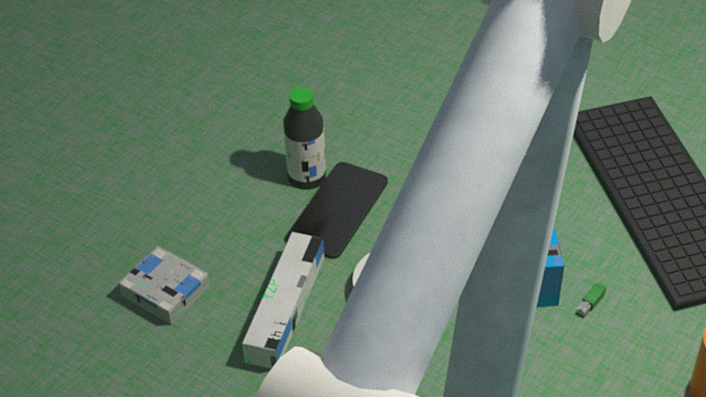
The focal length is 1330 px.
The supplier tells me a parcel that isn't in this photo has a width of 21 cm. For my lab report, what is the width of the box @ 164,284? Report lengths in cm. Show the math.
Depth ~ 160.9 cm
Edge pixels: (135, 268), (194, 301)
Size in pixels = sqrt((194 - 135)**2 + (301 - 268)**2) = 68 px
Real size = depth * size in pixels / focal length = 160.9 * 68 / 1330 = 8.2 cm
